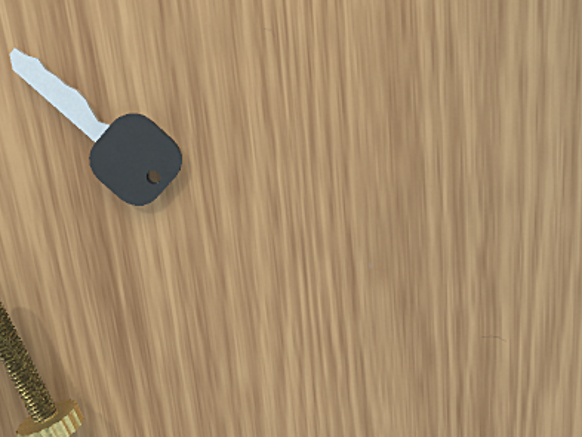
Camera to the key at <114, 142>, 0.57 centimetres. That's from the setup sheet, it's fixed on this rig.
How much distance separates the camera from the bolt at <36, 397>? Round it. 20 centimetres
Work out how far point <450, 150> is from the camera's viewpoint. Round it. 20 centimetres
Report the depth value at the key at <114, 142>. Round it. Roughly 19 centimetres. The 0.57 centimetres figure must have the wrong number or unit.
